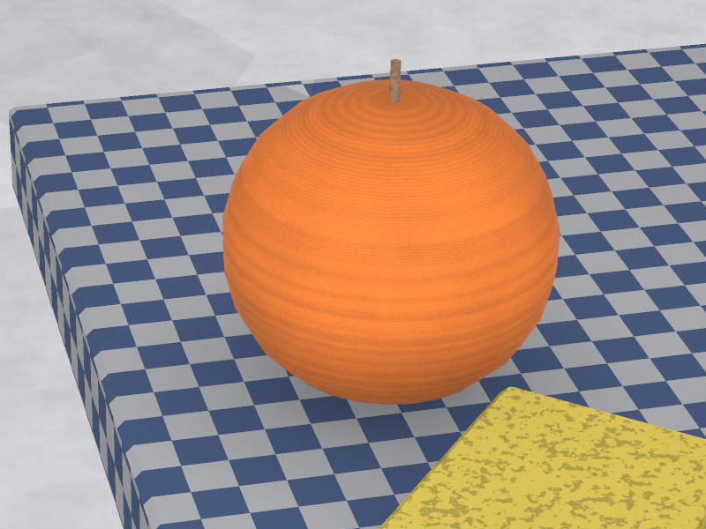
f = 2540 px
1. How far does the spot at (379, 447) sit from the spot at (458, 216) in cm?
6.4 cm
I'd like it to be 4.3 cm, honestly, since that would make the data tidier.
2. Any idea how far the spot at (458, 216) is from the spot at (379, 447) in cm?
6.4 cm
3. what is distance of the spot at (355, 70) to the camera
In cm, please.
259.3 cm
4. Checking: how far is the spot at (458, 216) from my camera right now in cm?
58.9 cm
